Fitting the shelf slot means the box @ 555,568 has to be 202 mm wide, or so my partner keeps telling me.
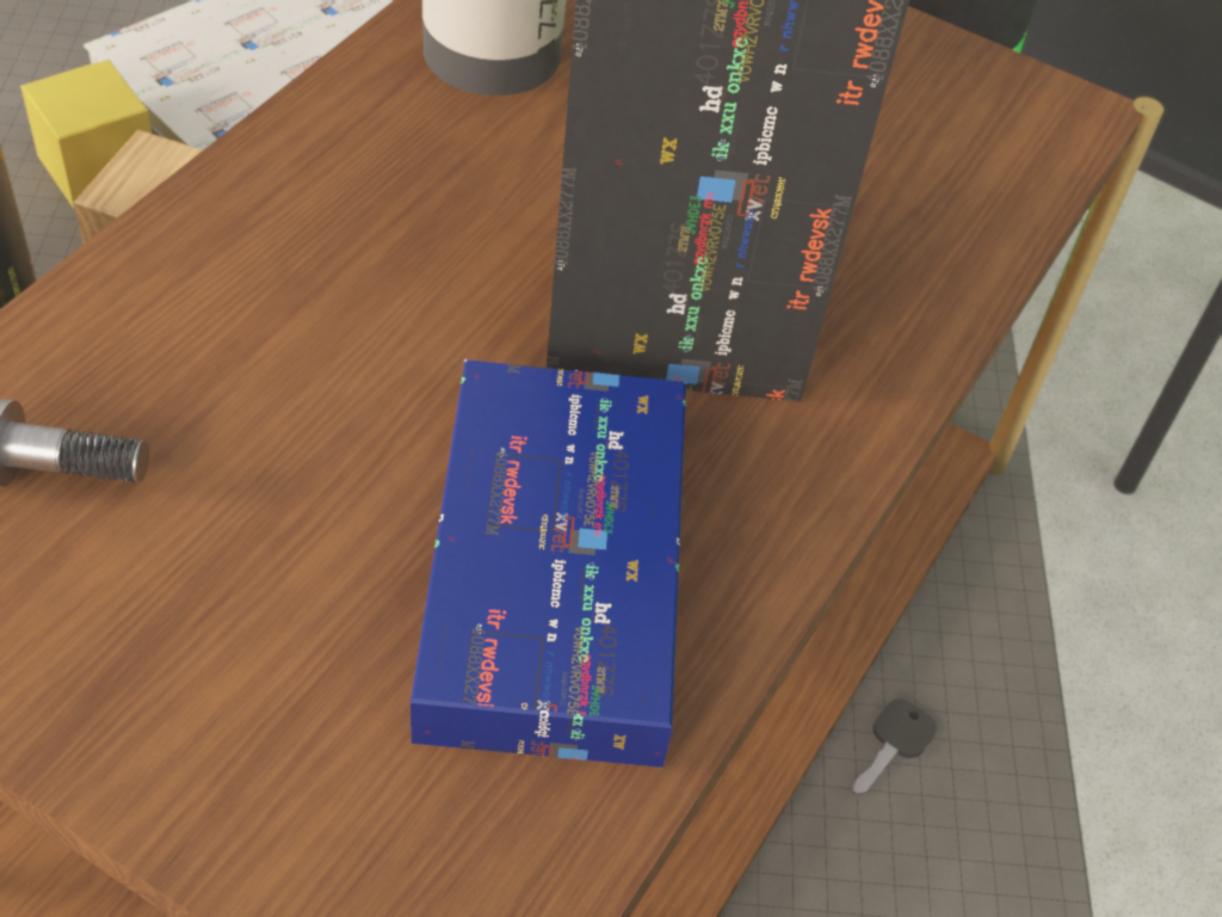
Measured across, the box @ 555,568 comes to 61 mm.
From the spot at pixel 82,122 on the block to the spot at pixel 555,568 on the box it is 466 mm.
